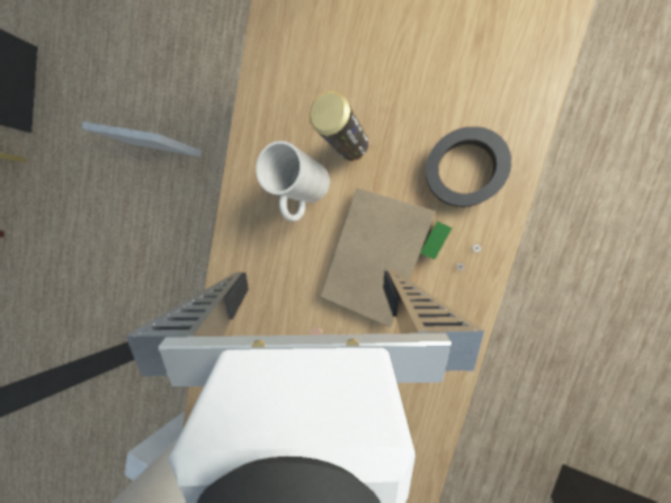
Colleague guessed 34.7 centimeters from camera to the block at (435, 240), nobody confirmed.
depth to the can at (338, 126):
33.3 centimeters
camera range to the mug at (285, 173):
46.7 centimeters
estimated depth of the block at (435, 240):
40.7 centimeters
